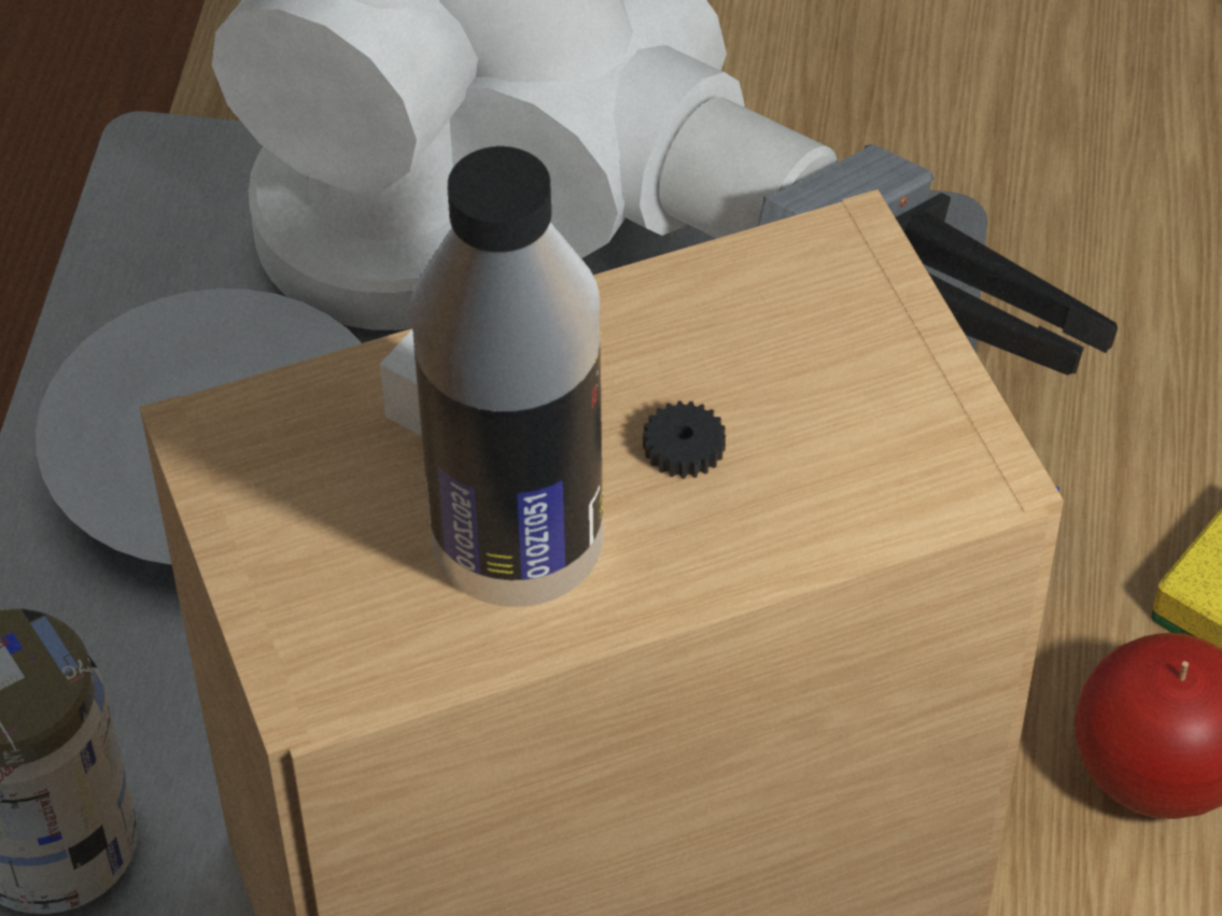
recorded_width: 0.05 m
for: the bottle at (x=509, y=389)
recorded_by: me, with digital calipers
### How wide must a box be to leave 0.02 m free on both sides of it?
0.09 m

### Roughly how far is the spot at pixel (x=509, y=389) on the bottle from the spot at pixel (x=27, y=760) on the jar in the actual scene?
0.314 m

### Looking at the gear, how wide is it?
0.025 m

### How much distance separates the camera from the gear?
0.926 m

